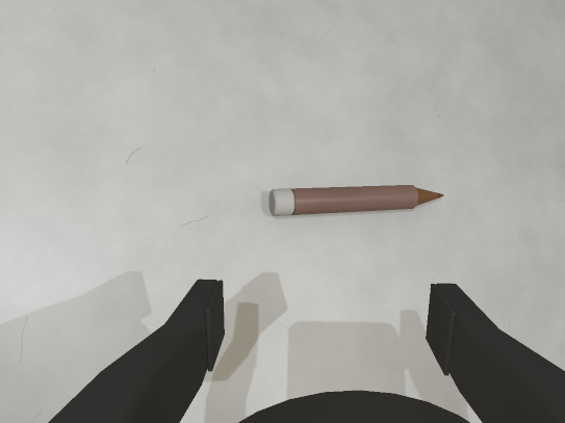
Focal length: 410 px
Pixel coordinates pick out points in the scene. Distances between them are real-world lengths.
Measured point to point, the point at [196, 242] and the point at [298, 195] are 2.5 in apart.
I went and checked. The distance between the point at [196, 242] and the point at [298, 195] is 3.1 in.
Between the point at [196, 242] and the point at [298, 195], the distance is 3.1 in.
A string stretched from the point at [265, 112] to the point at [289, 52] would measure 2.5 in.
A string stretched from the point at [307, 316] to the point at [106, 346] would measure 5.2 in.
